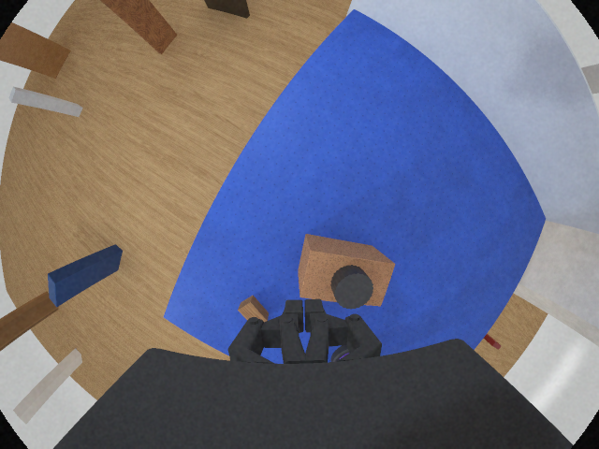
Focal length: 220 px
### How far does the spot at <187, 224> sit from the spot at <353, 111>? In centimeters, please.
124 cm

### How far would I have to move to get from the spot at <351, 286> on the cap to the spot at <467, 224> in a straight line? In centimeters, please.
33 cm

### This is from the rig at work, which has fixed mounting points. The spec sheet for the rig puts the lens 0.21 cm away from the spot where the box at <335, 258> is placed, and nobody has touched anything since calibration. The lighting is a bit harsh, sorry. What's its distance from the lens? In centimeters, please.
0.21 cm can't be right. It looks like about 27 cm.

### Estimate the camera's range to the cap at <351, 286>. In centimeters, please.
24 cm

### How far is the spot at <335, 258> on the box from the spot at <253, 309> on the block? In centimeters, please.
18 cm

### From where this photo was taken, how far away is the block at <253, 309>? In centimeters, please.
35 cm

